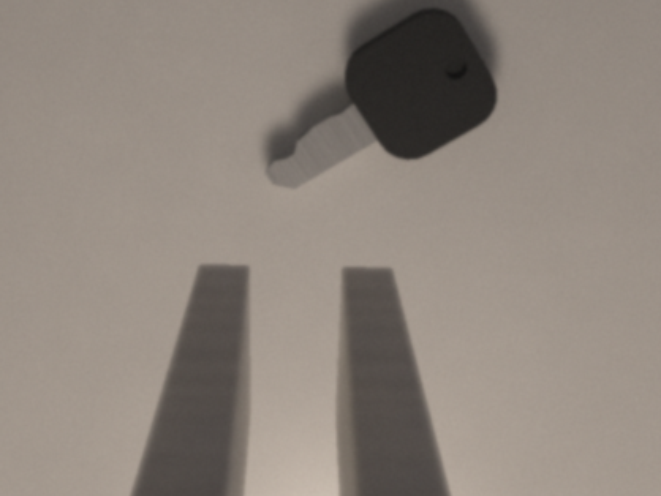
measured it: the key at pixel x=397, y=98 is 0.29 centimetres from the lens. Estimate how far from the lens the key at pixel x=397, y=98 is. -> About 17.3 centimetres, going by the photo. Is 0.29 centimetres a typo?
